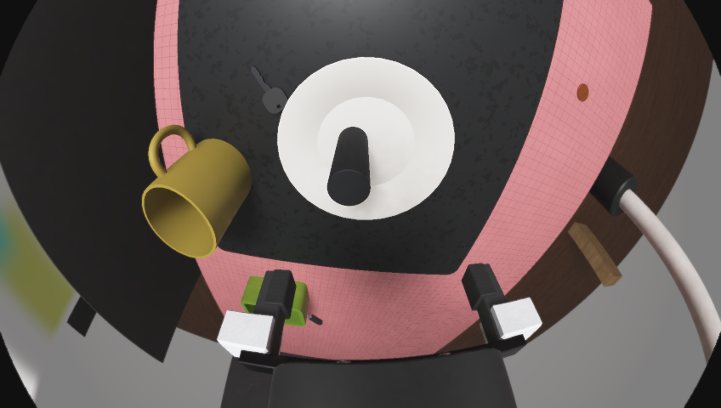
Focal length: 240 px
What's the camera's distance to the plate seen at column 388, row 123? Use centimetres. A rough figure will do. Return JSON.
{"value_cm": 21}
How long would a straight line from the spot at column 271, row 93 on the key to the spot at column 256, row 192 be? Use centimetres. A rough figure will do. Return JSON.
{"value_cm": 12}
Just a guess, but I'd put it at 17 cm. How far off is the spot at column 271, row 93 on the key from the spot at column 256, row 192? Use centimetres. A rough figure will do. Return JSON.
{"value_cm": 12}
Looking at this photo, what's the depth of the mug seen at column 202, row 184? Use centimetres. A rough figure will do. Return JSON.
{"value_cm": 17}
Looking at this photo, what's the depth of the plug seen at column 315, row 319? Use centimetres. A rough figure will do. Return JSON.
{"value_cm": 44}
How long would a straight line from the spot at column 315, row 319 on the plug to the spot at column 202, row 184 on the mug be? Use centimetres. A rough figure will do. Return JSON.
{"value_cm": 37}
